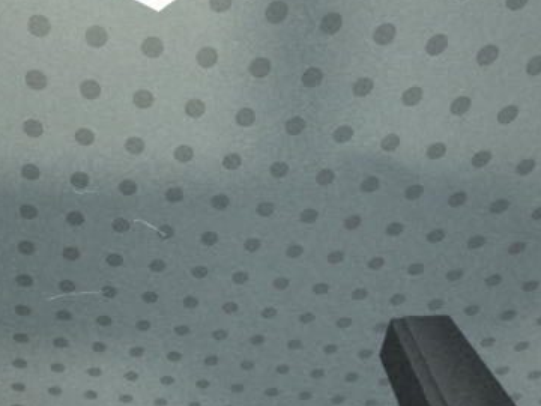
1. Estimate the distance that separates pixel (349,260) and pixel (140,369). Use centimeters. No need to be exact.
9 centimeters
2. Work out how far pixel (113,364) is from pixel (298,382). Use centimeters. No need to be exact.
7 centimeters
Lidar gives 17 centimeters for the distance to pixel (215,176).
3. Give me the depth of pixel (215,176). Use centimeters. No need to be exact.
17 centimeters
